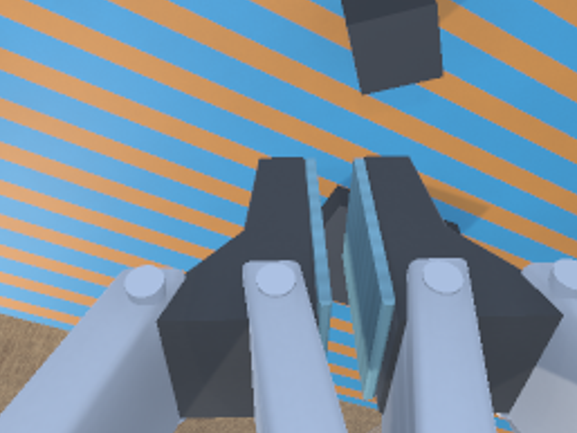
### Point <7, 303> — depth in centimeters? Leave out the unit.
24.2

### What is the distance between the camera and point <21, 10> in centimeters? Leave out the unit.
13.9

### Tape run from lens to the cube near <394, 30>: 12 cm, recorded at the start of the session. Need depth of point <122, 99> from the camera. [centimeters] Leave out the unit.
15.6

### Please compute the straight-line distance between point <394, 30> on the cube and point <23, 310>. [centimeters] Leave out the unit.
19.8

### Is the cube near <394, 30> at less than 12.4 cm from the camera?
Yes.

